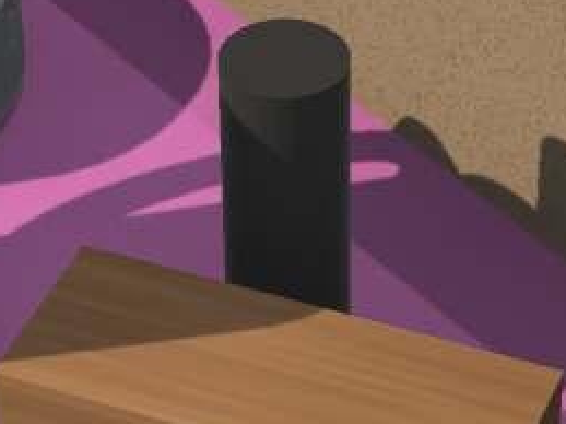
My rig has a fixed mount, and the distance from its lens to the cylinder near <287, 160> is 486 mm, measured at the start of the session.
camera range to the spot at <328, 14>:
569 mm
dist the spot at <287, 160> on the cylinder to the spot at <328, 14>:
89 mm
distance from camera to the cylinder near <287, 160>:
486 mm
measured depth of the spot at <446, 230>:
543 mm
